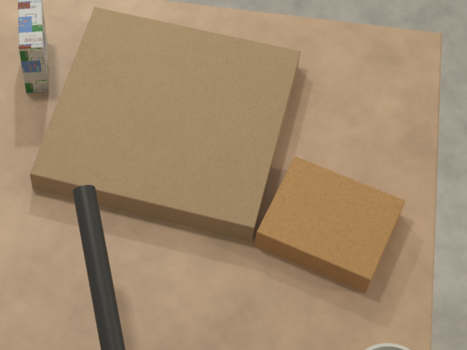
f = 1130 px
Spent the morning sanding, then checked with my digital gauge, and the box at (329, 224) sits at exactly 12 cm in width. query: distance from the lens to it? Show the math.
Actual size = 12.0 cm (given)
Endpoints: (273, 199), (385, 246)
Size in the image = √((385 − 273)² + (246 − 199)²) = 121 px
Distance = focal length × actual size ÷ size in the image = 1130 × 12.0 ÷ 121 = 112.1 cm
